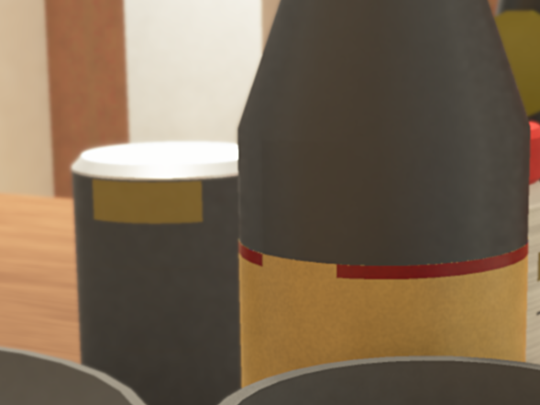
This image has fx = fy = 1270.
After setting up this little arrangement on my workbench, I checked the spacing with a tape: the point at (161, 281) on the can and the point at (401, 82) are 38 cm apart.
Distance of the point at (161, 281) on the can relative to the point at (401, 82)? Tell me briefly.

You said it's 38 cm.

